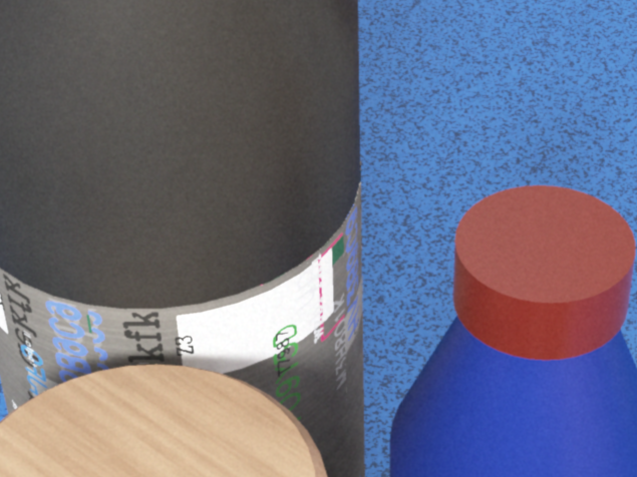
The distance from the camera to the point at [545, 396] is 27.8 cm.
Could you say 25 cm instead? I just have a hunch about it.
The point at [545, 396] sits 27.8 cm from the camera.
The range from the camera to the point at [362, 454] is 35.8 cm.
